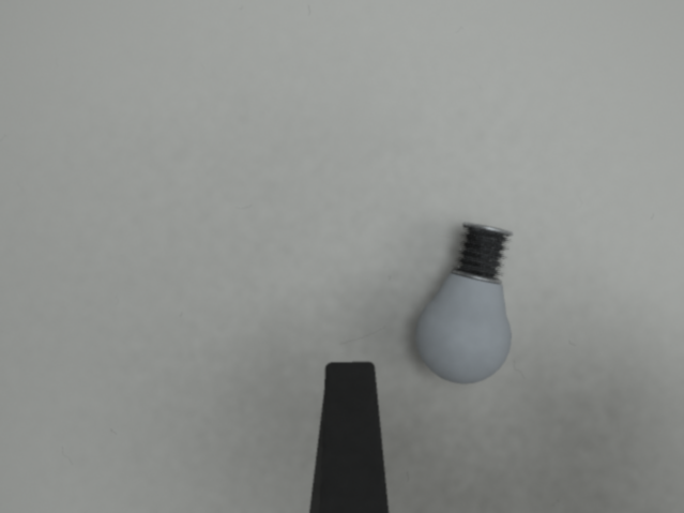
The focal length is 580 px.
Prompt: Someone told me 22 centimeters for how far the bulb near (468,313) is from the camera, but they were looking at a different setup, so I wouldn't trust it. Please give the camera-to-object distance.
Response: 17.7 centimeters

